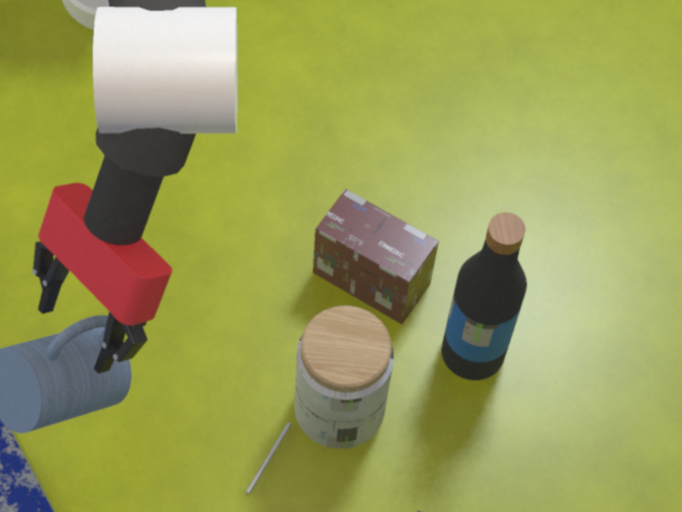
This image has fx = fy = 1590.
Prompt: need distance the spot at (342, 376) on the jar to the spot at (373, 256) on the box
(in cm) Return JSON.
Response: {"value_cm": 15}

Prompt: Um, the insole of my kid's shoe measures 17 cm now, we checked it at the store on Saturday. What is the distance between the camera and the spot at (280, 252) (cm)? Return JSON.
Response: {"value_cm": 153}

